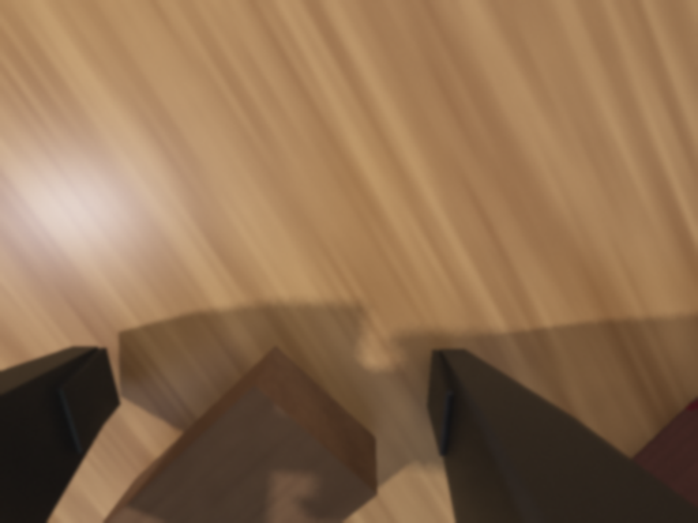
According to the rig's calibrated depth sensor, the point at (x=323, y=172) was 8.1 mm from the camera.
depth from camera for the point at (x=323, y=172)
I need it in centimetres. I think there's been a mix-up: it looks like 8.1 centimeters, not 8.1 mm.
